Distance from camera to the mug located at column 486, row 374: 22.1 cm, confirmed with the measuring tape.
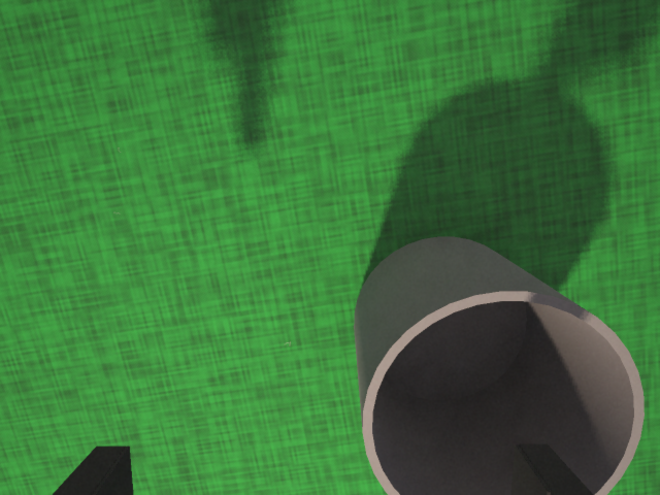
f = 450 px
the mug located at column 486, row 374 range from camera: 22.1 cm
